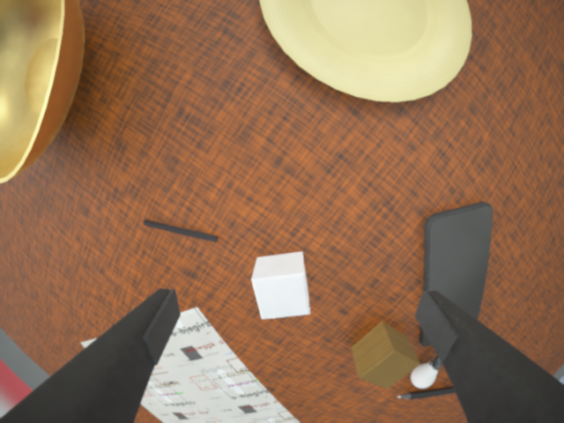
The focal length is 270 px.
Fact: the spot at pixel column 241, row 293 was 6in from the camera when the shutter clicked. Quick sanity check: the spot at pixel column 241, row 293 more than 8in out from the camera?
no
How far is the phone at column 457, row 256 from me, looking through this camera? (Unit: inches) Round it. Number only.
5
